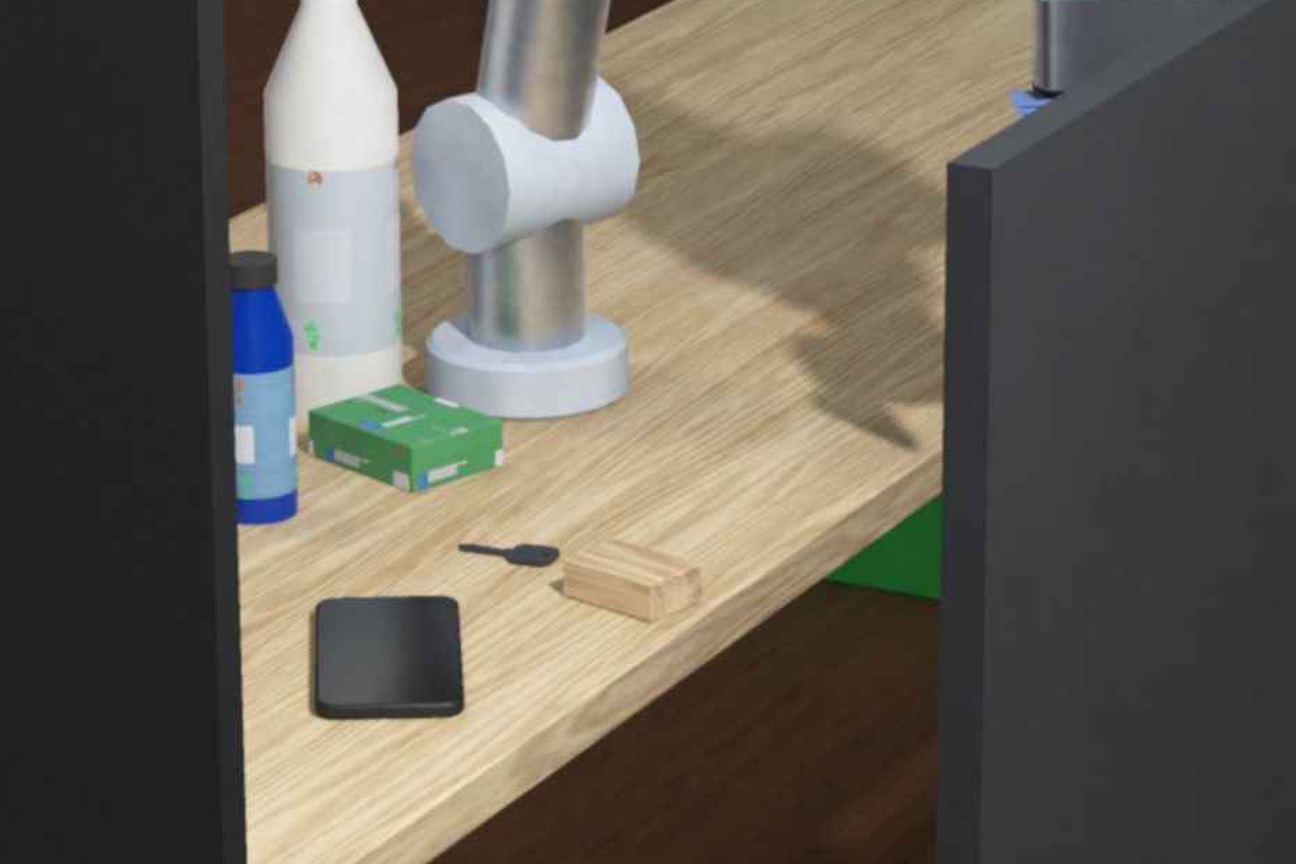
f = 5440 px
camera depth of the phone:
2.74 m.
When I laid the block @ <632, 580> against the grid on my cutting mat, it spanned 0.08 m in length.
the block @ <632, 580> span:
0.08 m.
